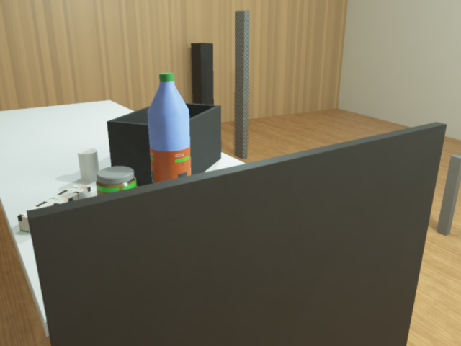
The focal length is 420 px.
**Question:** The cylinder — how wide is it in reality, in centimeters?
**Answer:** 5.1 centimetres

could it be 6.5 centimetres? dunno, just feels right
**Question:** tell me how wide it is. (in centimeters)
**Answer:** 5.1 centimetres

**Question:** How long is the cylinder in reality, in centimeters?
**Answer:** 9 centimetres

